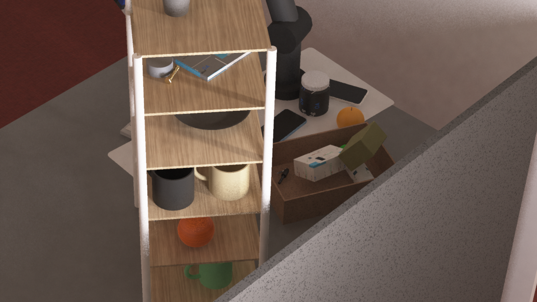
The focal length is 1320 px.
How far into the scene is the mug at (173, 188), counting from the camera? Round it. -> Approx. 9 feet.
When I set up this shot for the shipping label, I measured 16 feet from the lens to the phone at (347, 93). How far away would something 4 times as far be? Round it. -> 64 feet.
